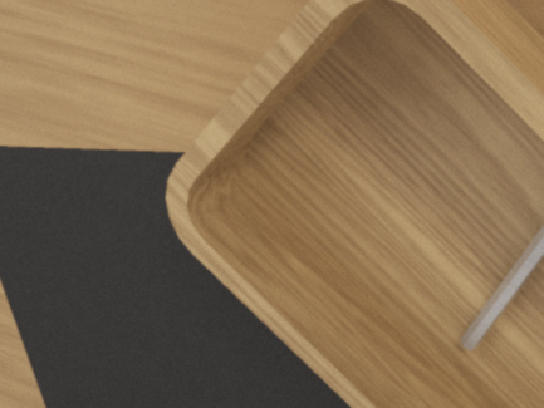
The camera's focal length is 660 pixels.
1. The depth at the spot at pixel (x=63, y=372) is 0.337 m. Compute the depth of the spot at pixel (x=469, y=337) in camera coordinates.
Along the camera's viewing axis, the spot at pixel (x=469, y=337) is 0.221 m out.
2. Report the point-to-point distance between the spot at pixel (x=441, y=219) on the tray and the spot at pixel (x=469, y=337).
The spot at pixel (x=441, y=219) on the tray and the spot at pixel (x=469, y=337) are 0.043 m apart.
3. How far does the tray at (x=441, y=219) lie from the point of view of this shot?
Relative to the camera, the tray at (x=441, y=219) sits at a depth of 0.211 m.
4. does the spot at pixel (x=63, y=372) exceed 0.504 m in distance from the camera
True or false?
false
